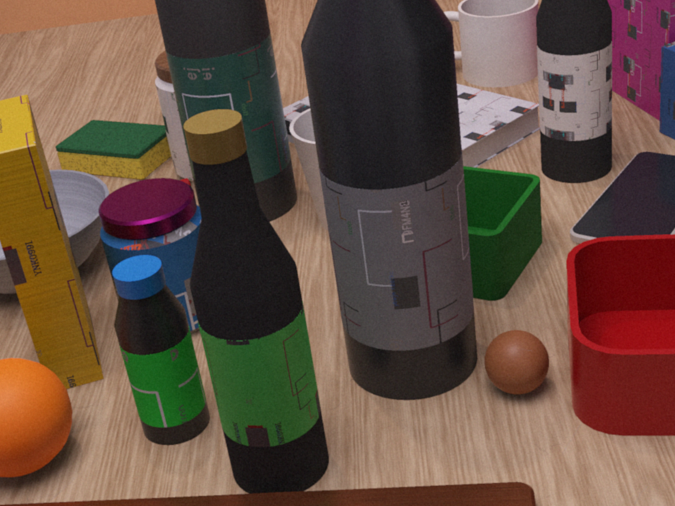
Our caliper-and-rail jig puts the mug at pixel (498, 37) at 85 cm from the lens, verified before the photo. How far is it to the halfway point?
42.5 cm
